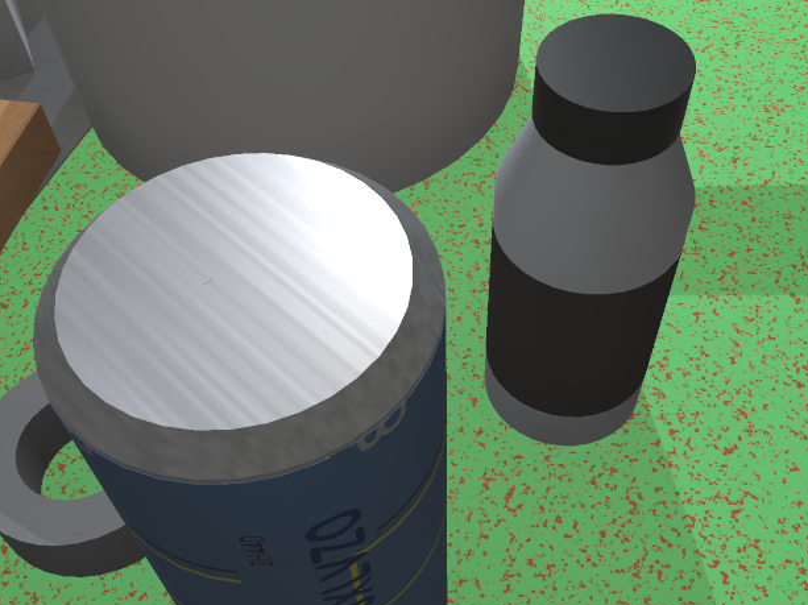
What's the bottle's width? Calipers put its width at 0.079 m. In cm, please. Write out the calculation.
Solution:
Real span ≈ 7.9 cm (given)
Answer: 7.9 cm
